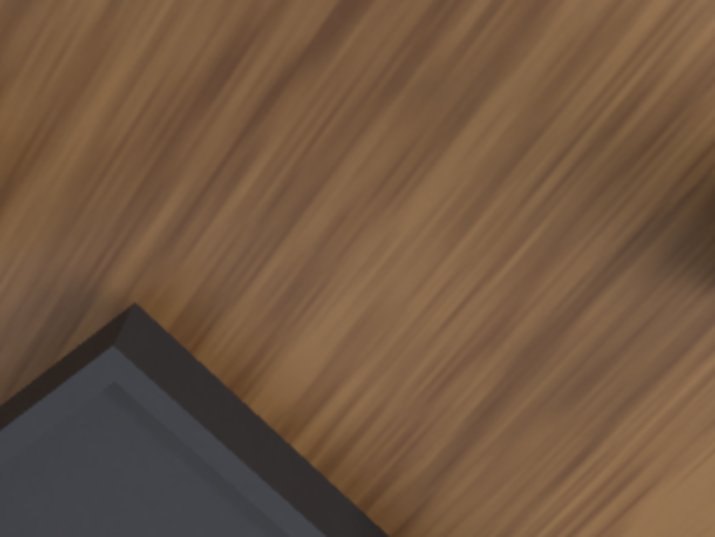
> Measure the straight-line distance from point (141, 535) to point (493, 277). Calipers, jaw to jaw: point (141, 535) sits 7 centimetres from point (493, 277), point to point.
7 centimetres
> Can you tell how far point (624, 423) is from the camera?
15.6 centimetres
